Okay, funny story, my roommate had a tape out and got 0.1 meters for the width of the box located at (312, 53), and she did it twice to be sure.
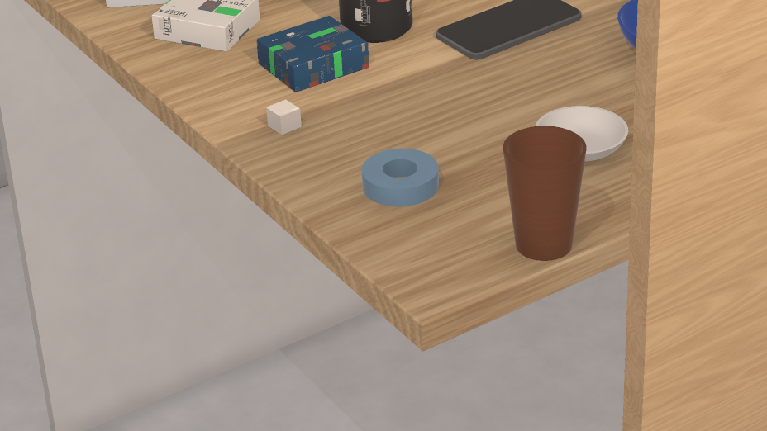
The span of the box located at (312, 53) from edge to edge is 0.1 meters.
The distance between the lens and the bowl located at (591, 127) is 1.74 meters.
